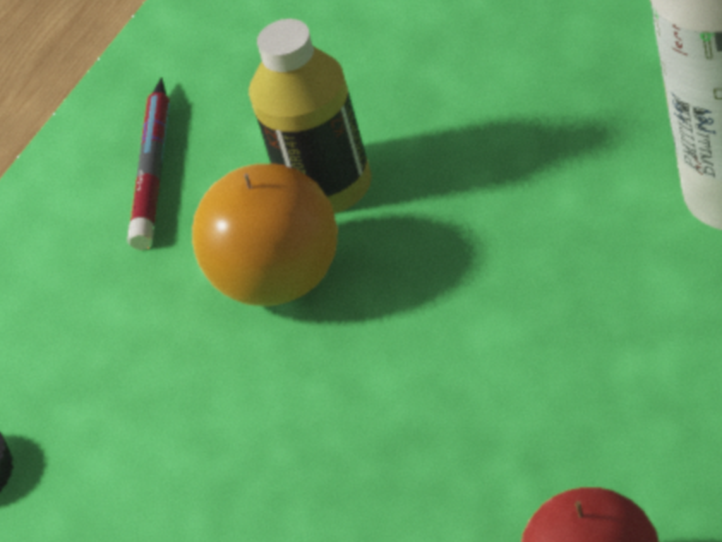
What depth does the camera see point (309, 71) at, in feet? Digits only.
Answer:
5.4
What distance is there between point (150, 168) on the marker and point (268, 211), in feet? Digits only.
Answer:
0.5
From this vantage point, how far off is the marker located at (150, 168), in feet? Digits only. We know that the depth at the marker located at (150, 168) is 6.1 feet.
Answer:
6.1
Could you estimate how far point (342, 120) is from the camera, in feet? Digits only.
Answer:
5.8
